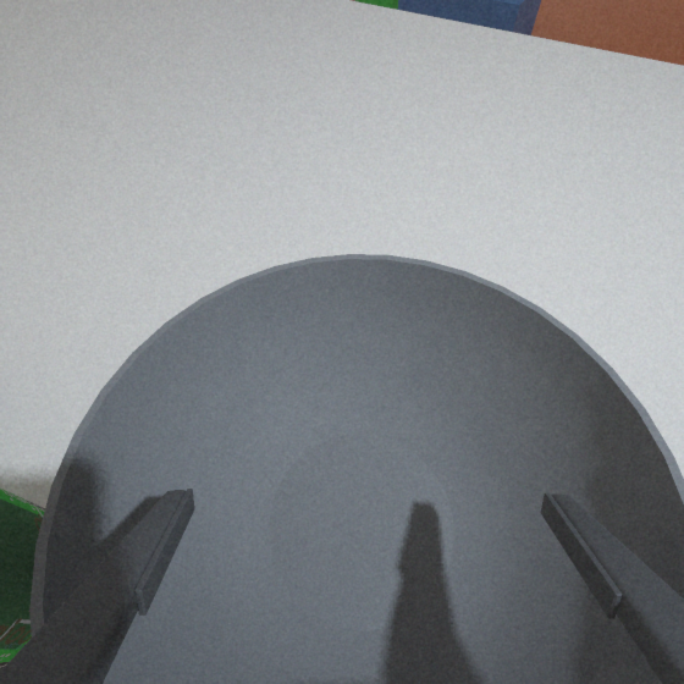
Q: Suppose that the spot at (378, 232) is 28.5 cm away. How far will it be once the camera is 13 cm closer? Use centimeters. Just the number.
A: 15.5
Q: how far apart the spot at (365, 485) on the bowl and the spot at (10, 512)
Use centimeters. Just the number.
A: 12.4
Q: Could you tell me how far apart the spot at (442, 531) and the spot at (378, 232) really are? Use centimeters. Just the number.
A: 18.8
